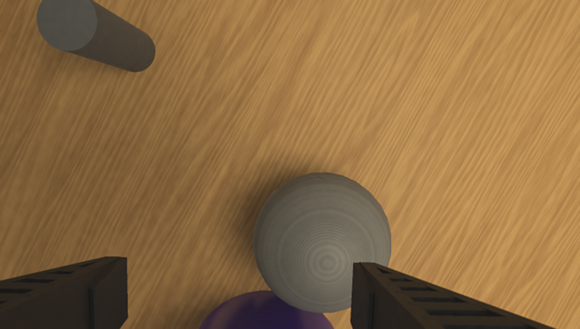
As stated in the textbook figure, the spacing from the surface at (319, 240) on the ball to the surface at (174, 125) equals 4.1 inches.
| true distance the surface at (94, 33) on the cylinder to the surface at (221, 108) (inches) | 3.1 |
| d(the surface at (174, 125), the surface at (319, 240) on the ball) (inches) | 4.1 |
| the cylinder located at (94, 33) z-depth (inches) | 6.1 |
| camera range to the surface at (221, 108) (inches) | 8.8 |
